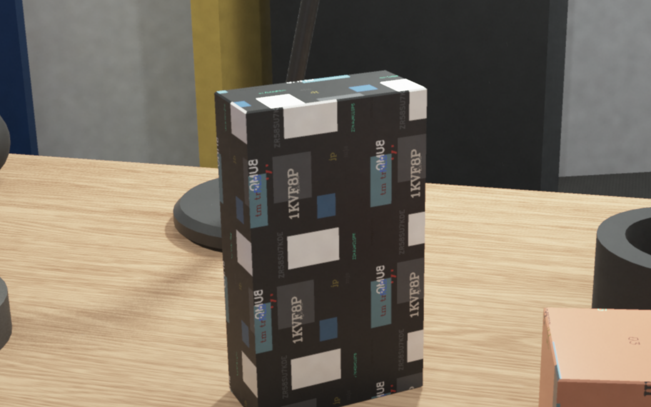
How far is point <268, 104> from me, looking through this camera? 0.505 m
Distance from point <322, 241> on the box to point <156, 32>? 2.598 m
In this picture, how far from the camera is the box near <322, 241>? 0.53 m
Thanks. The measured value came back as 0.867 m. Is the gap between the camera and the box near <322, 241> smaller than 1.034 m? Yes
